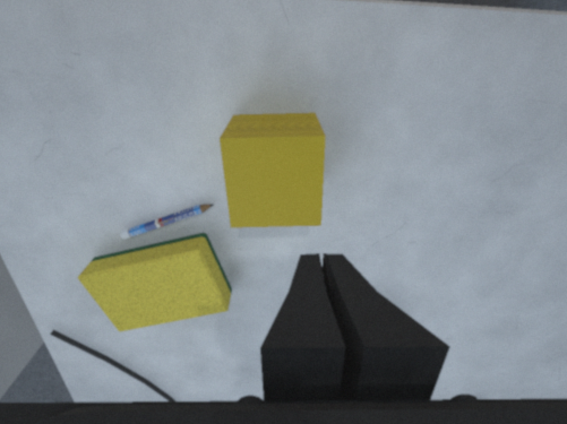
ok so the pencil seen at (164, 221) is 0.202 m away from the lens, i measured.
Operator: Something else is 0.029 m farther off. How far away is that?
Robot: 0.231 m
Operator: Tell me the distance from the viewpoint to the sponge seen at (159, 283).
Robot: approximately 0.207 m
